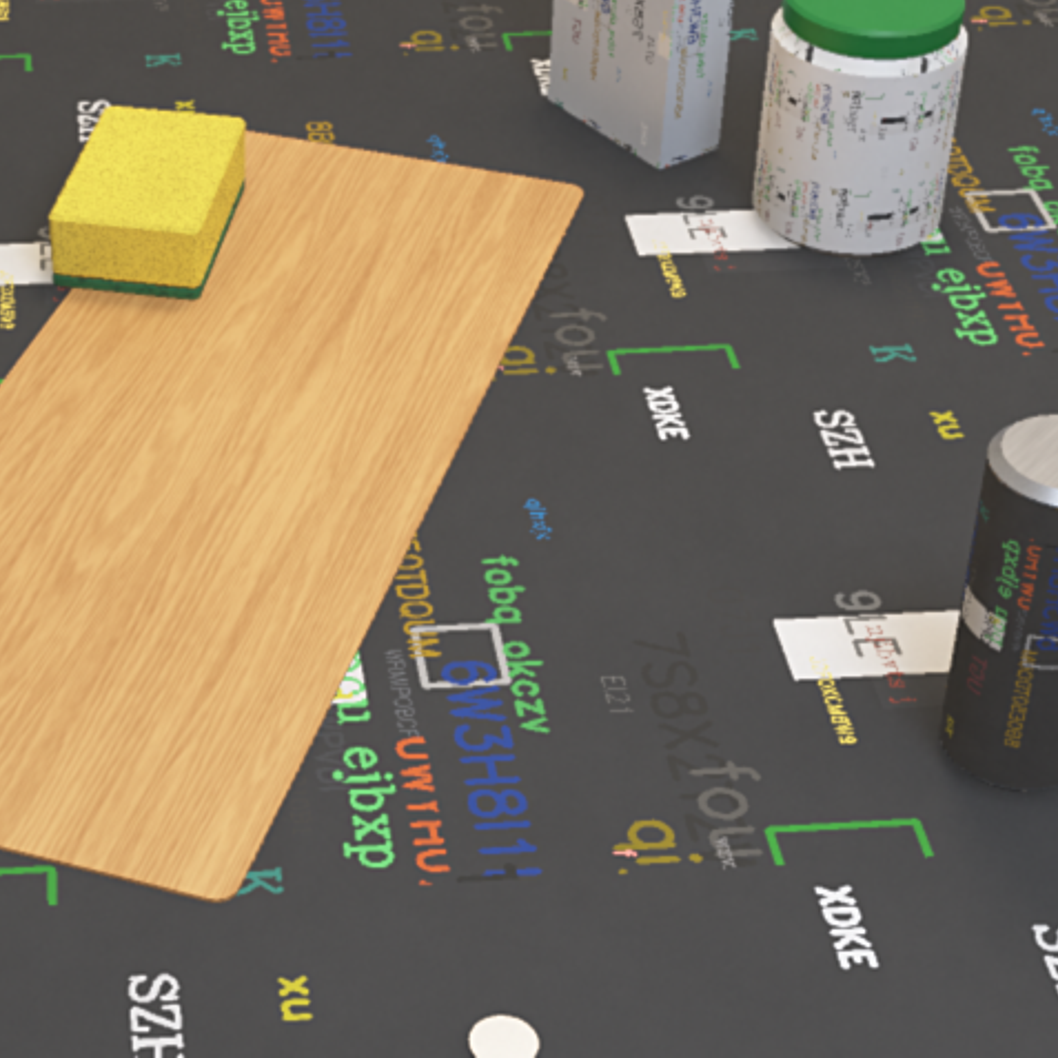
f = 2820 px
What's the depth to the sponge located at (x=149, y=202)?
The sponge located at (x=149, y=202) has a depth from the camera of 1.29 m.
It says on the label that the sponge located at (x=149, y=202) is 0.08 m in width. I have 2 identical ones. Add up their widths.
That would be 0.16 m.
